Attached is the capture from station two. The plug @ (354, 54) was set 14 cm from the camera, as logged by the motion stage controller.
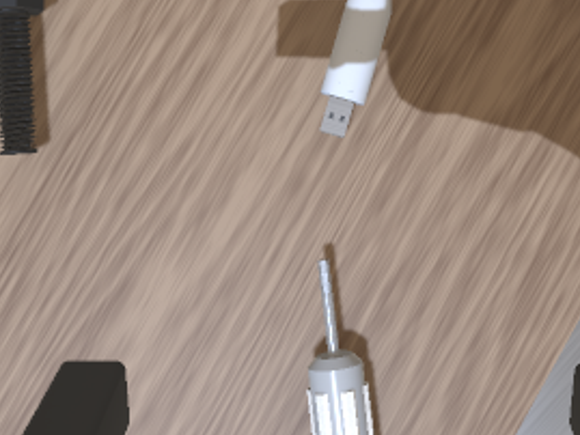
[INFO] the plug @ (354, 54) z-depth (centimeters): 14
